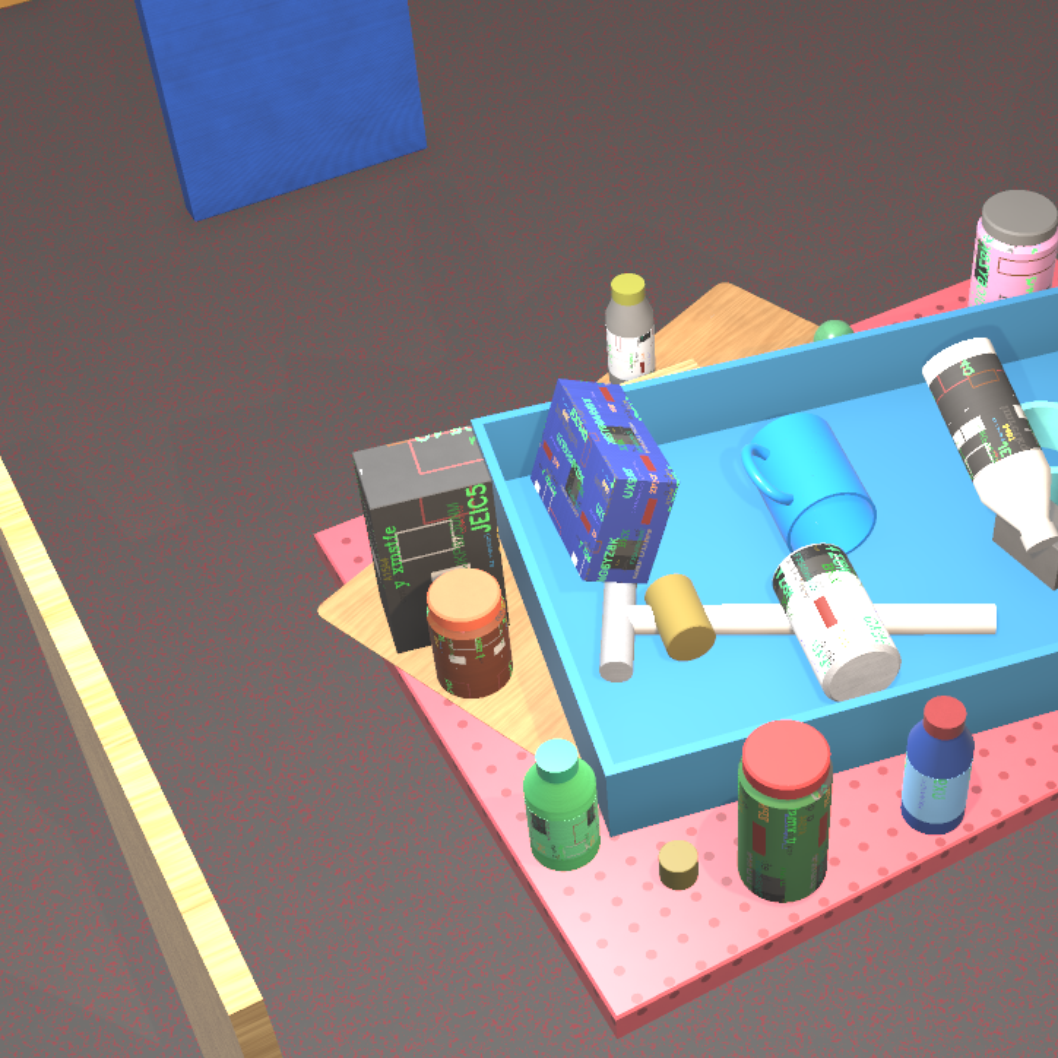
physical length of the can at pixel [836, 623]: 0.13 m
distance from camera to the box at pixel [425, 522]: 1.45 m
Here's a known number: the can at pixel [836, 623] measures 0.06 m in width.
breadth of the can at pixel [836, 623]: 0.06 m
